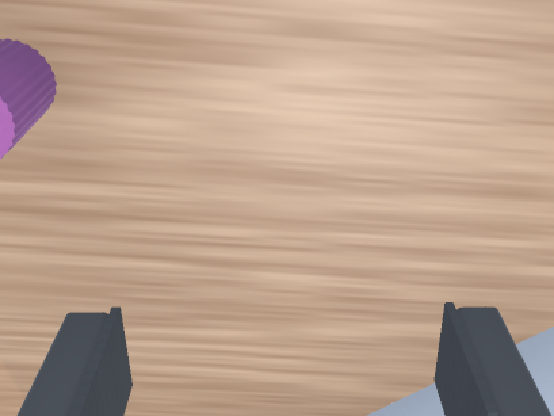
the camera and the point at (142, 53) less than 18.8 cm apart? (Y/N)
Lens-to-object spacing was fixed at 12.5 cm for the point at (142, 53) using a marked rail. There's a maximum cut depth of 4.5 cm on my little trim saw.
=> Y
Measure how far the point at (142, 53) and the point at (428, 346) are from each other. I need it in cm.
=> 11 cm
